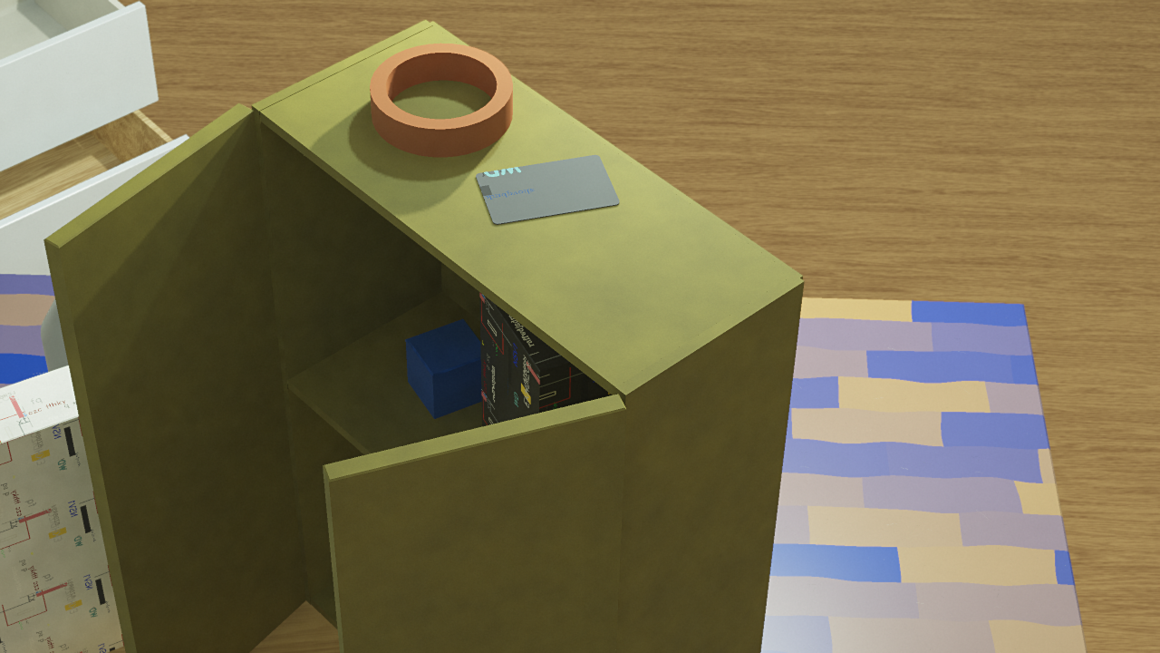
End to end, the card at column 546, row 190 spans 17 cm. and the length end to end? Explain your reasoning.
True size = 17.0 cm (from the question)
So the length is 17.0 cm.
